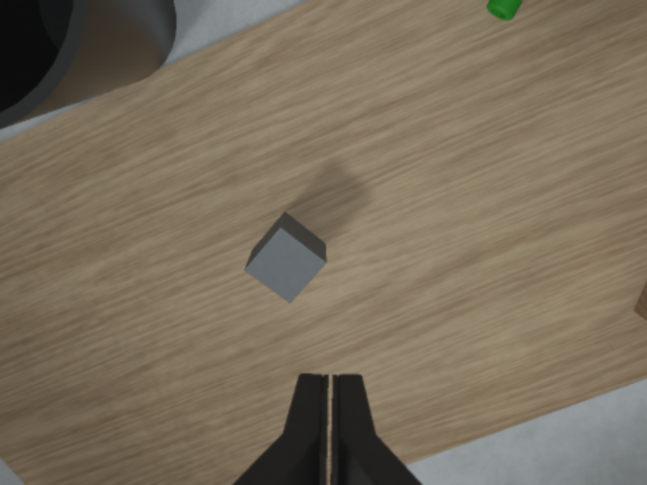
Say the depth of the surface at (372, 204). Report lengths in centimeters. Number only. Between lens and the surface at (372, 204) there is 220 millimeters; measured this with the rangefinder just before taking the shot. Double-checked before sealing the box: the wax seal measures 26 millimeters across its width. 22
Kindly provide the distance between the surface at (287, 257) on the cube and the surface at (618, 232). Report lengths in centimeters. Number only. 17.3
